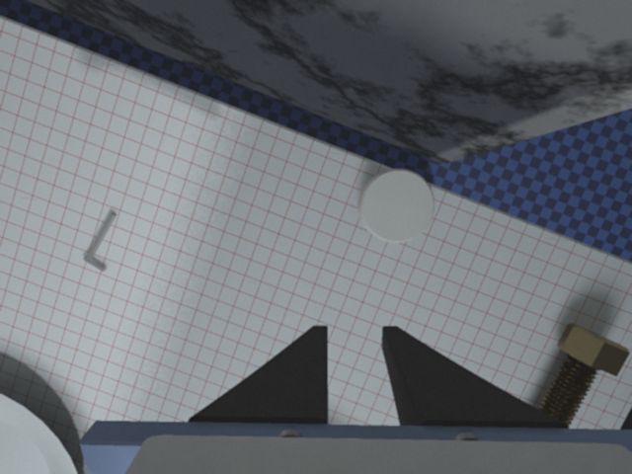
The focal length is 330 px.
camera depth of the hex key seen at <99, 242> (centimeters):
23.5
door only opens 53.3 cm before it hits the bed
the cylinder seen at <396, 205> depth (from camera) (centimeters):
21.2
